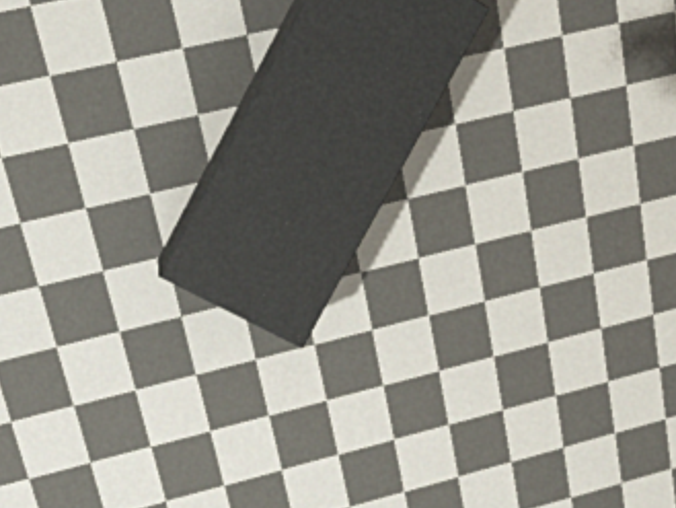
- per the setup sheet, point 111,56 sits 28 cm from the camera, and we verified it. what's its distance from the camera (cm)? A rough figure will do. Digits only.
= 28
